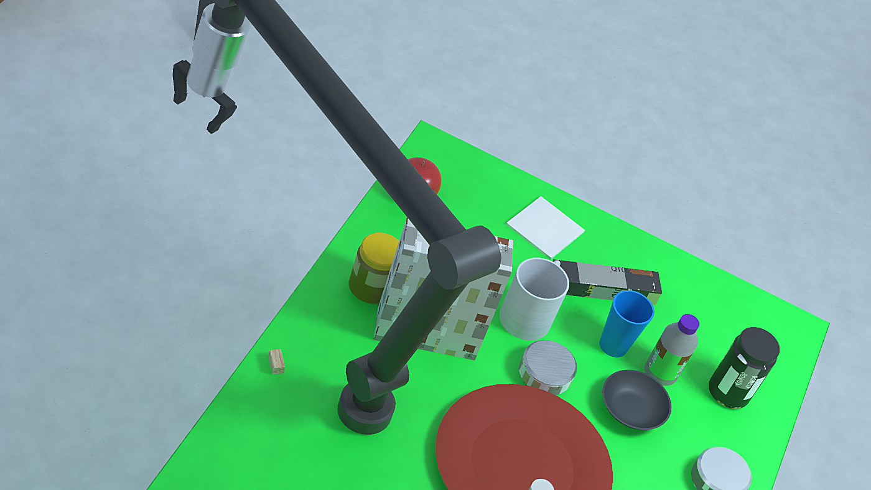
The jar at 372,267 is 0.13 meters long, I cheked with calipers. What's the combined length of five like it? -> Going by the figure you gave, it's 0.65 meters.
